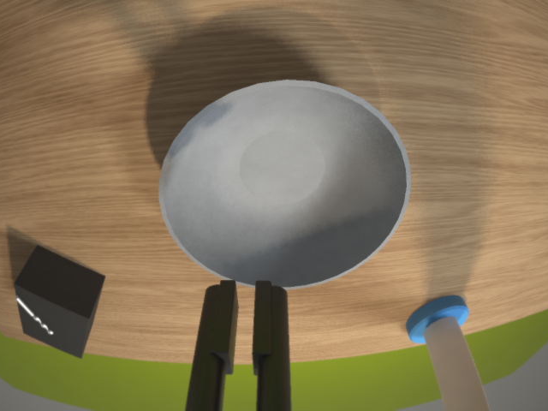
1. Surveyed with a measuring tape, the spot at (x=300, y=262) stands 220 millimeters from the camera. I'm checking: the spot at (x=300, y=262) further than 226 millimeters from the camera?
Nope.
